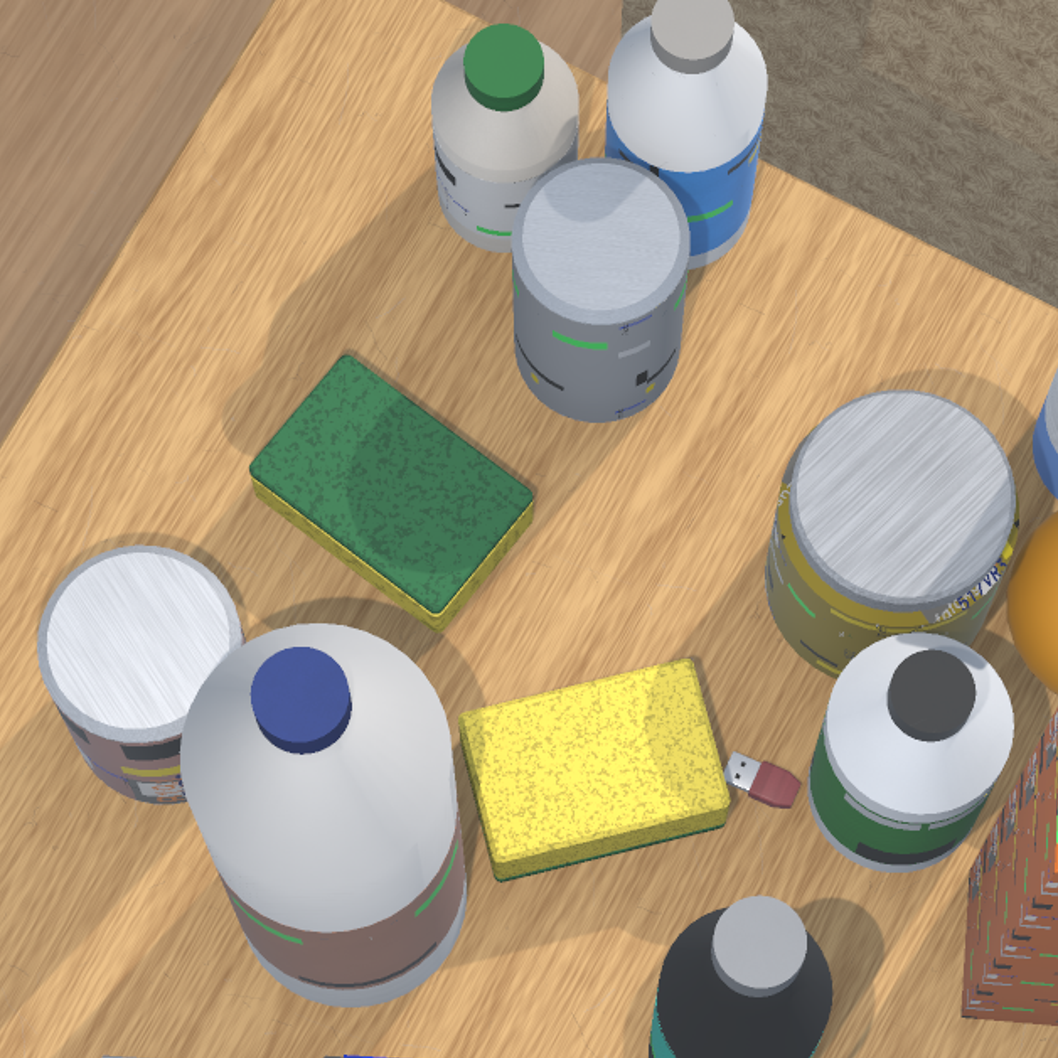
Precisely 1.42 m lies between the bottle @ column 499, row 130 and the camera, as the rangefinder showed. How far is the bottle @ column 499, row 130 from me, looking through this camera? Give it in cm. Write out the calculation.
Depth = 142.0 cm (given)
So the depth is 142.0 cm.
